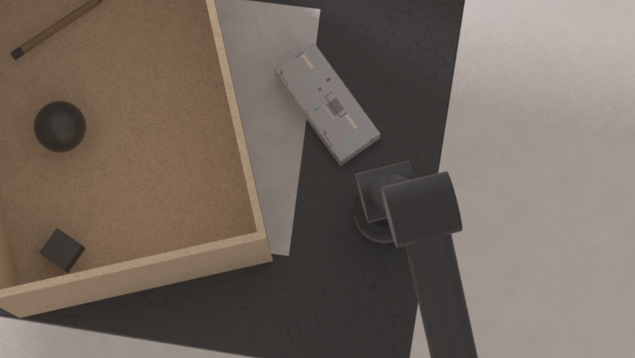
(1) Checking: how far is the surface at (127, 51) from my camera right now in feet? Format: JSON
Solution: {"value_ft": 8}
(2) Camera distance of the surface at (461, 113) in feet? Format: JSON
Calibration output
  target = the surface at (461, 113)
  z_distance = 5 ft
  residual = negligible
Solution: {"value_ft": 5}
